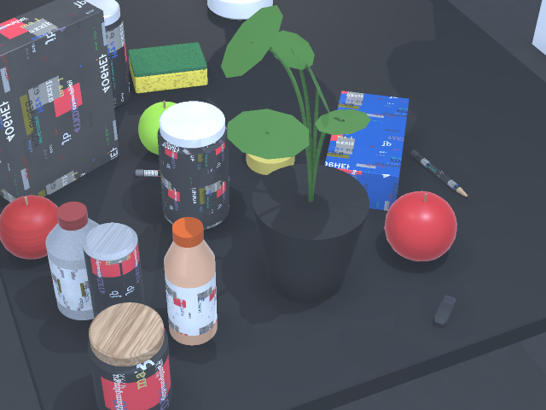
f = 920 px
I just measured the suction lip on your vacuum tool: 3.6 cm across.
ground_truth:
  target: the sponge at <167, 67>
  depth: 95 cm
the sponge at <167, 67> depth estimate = 95 cm
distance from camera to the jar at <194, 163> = 74.5 cm
